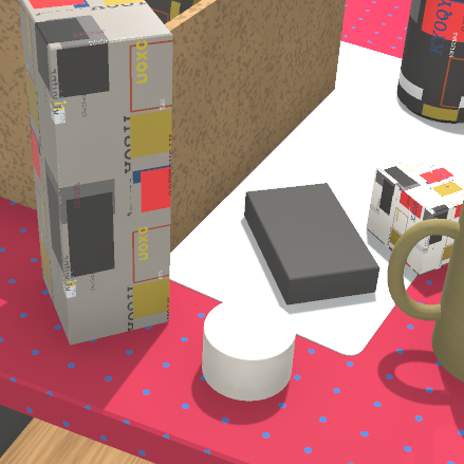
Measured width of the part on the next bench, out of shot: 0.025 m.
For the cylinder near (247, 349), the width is 0.05 m.
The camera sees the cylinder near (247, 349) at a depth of 0.55 m.
